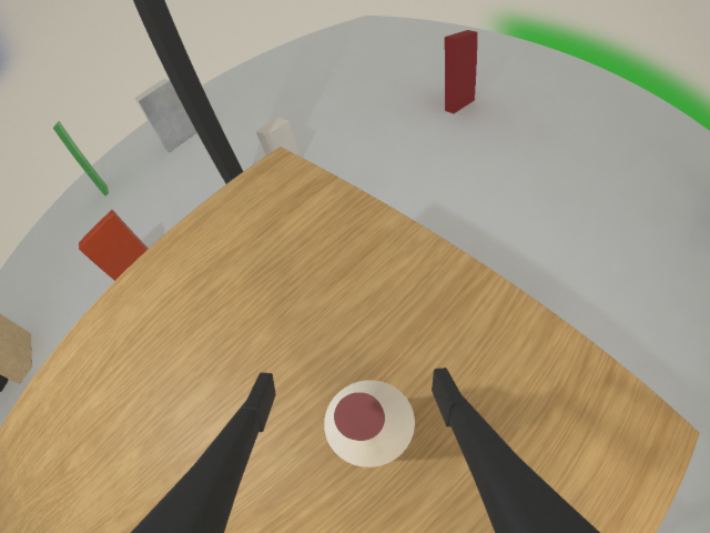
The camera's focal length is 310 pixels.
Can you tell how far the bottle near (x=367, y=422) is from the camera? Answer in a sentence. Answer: The bottle near (x=367, y=422) sits about 16.6 cm away.
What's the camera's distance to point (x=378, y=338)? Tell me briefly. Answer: Somewhere near 37.8 cm.
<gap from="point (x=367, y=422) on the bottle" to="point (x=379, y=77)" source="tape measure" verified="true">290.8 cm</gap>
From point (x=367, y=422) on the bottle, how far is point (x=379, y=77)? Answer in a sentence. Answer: It comes to 290.8 cm.
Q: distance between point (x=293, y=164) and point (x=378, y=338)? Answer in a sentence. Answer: It comes to 41.2 cm.
